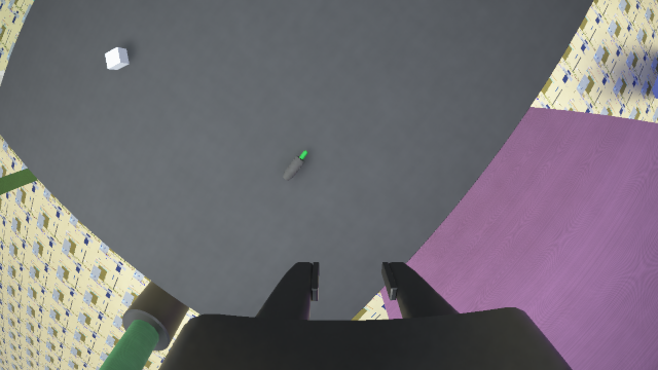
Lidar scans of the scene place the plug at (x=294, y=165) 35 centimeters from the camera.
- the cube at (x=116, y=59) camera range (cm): 30
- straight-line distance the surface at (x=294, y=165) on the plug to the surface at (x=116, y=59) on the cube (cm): 26
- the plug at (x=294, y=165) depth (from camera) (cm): 35
